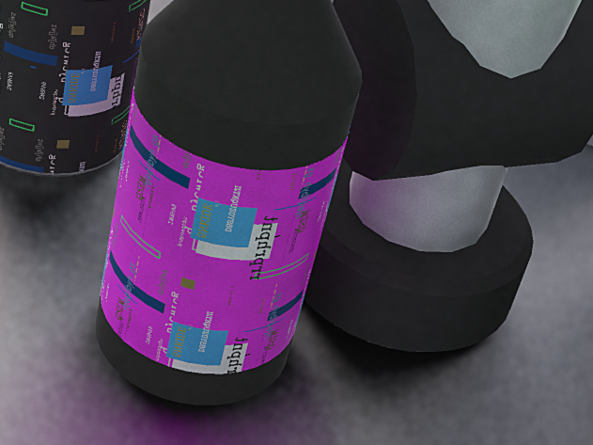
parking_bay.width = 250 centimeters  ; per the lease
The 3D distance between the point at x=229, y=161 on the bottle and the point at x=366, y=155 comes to 8.1 centimeters.
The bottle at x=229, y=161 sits 44.9 centimeters from the camera.
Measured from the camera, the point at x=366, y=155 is 51.7 centimeters away.
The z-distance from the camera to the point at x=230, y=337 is 49.4 centimeters.
